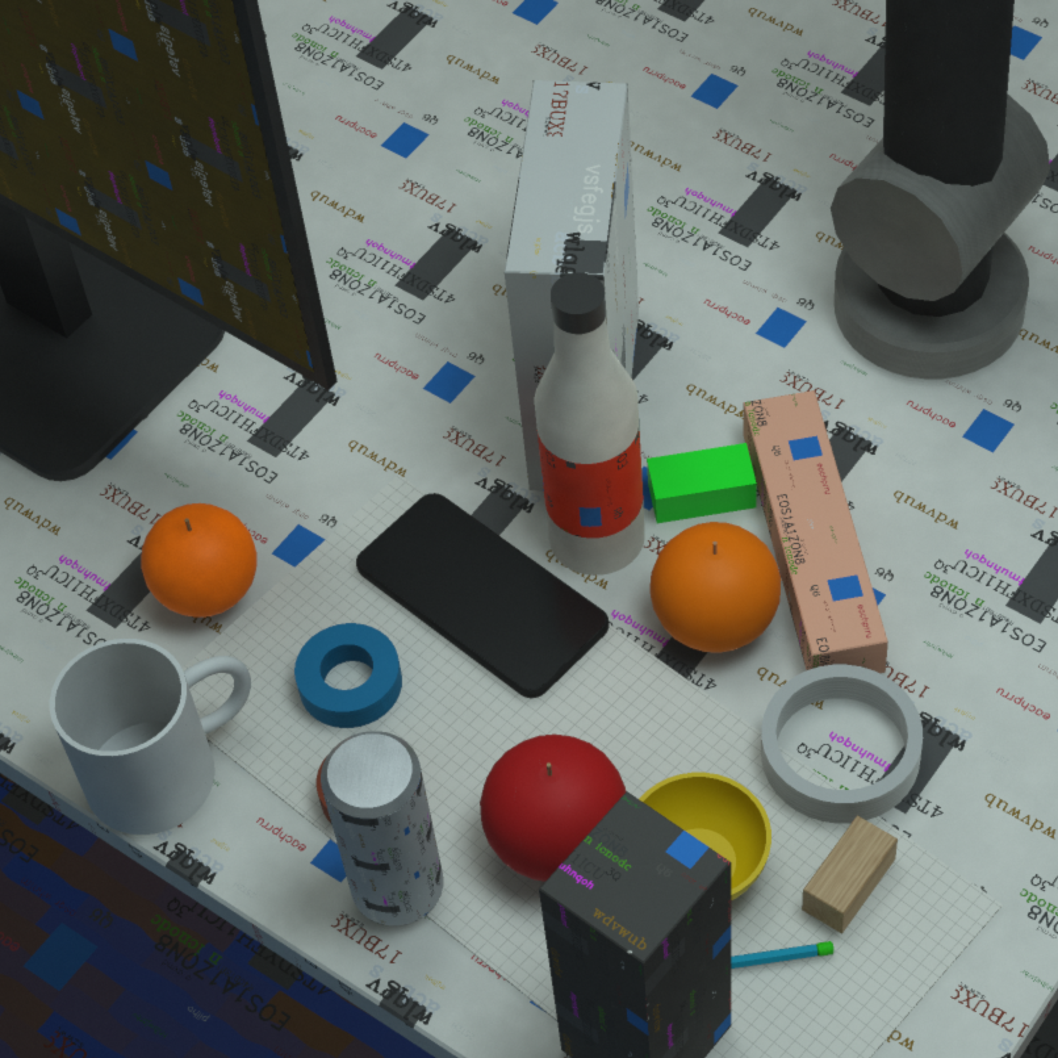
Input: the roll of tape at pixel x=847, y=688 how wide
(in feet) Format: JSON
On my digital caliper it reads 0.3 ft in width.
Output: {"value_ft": 0.3}
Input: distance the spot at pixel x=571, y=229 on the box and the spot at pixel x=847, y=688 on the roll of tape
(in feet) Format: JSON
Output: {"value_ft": 1}
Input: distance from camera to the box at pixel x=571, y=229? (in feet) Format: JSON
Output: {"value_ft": 4.7}
